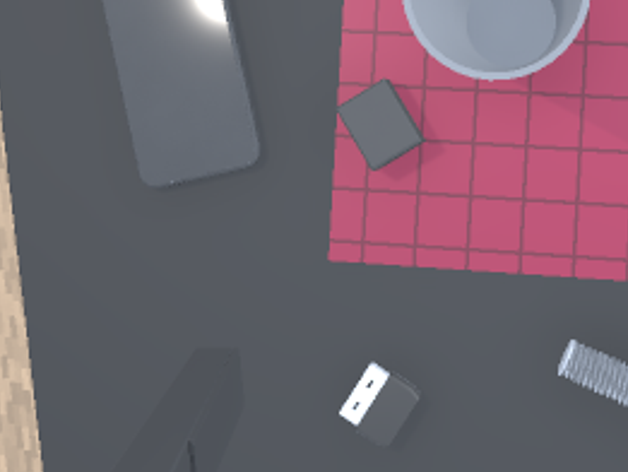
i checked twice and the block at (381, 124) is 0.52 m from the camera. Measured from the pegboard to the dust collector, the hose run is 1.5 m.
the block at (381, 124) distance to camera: 0.52 m.
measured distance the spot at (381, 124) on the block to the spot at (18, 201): 0.252 m.
